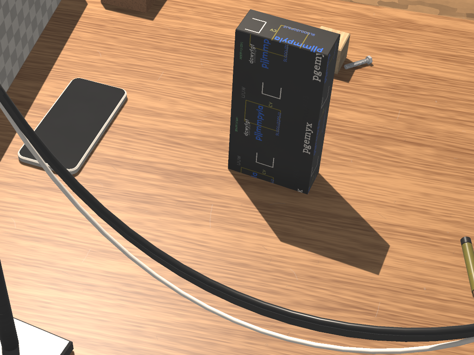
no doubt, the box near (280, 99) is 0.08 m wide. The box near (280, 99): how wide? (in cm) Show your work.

Physical size ≈ 8.0 cm (your figure)
No estimate is needed, so the answer is 8.0 cm.
